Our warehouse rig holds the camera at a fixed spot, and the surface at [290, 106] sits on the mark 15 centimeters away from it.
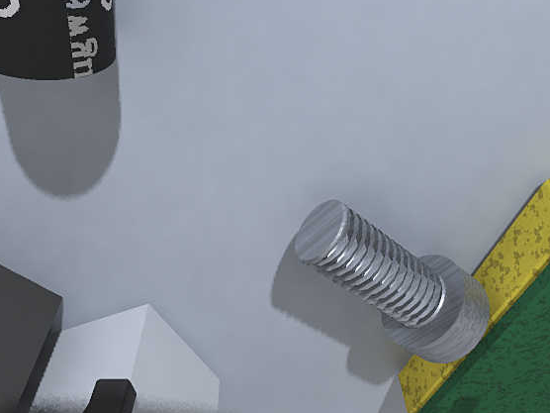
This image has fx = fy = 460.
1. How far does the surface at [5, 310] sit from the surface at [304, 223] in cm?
11.9 centimeters
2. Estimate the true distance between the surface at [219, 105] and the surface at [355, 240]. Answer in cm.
6.2 centimeters
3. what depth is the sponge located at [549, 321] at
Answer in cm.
16.9 centimeters
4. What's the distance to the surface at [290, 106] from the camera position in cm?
15 centimeters
